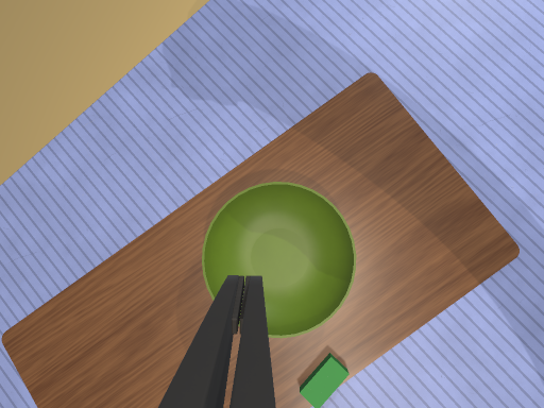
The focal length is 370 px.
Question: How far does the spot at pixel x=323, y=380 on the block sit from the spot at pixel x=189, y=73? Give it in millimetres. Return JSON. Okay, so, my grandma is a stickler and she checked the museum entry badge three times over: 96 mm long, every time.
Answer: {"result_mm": 447}

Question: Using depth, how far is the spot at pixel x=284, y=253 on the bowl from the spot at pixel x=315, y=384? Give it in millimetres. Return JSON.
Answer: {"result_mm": 161}

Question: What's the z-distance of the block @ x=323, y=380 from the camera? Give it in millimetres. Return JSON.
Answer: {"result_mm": 450}

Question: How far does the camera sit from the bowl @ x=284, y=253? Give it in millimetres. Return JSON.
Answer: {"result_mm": 489}

